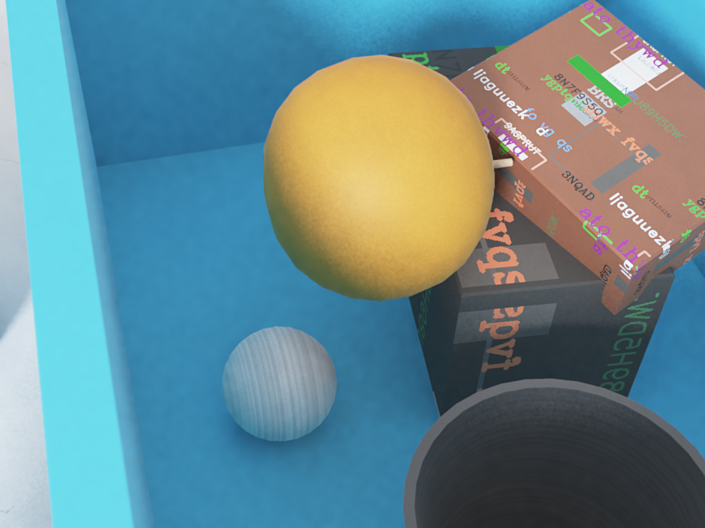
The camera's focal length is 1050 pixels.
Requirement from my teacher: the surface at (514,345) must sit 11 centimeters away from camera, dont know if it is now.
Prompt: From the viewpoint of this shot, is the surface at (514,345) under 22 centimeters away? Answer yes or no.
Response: No

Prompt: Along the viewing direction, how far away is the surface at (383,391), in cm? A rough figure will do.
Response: 39 centimeters

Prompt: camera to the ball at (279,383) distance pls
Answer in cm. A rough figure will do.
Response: 35 centimeters

